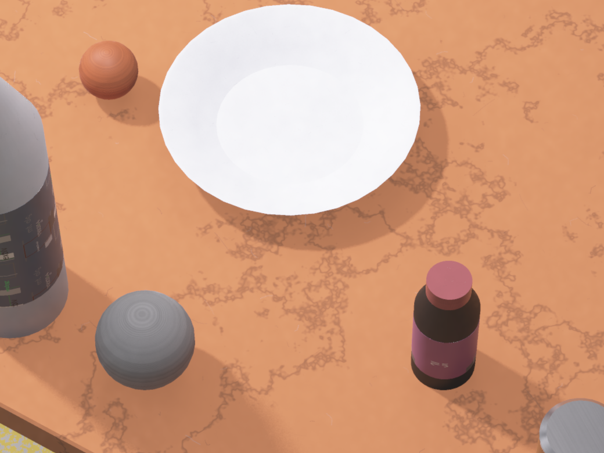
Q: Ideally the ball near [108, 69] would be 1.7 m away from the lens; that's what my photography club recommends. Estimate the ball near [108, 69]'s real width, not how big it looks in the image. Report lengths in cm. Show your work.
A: Distance from the camera ≈ 179.1 cm
Endpoints: (79, 70), (137, 70)
Apparent span = 137 - 79 = 58 px
Focal length ≈ 2490 px
True span = distance from the camera × apparent span / focal length = 179.1 × 58 / 2490 = 4.2 cm
